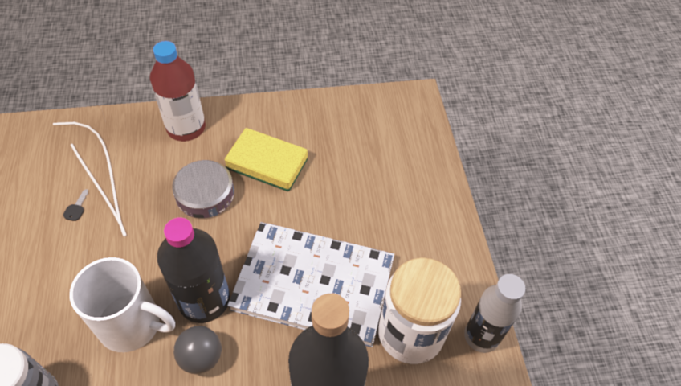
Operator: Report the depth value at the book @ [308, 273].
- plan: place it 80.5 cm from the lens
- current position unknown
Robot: 81.2 cm.
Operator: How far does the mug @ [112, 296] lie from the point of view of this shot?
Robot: 78.3 cm.
